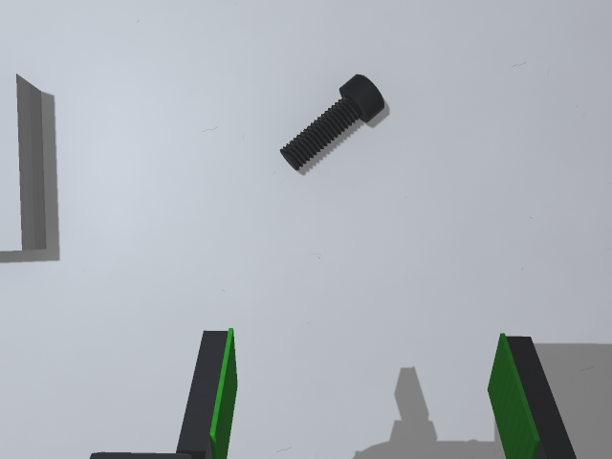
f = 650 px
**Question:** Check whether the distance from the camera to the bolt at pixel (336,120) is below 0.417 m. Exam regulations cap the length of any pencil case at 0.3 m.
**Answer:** yep

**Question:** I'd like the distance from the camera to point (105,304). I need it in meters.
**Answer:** 0.36 m

